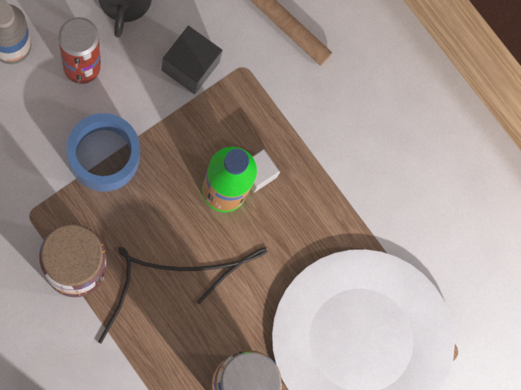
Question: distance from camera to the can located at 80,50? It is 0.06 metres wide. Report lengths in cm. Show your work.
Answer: Physical size ≈ 6.0 cm (as stated)
Endpoints: (60, 51), (99, 49)
Size in the image = √((99 − 60)² + (51 − 49)²) = 39 px
Focal length ≈ 1190 px
Distance from the camera = focal length × physical size / size in the image = 1190 × 6.0 / 39 = 183.1 cm
